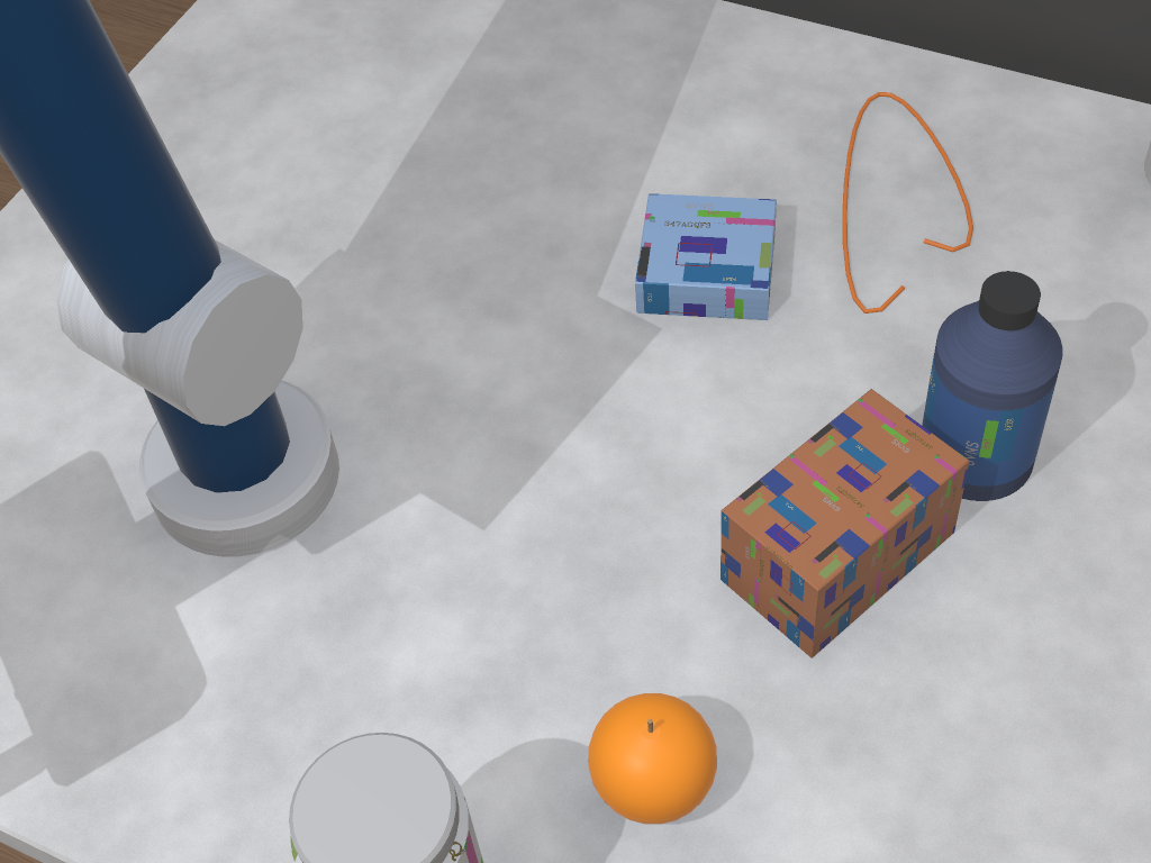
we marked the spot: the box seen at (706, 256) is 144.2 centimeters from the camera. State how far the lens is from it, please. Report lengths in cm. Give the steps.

Depth = 144.2 cm (given)
There's nothing to calculate: the depth is 144.2 cm.
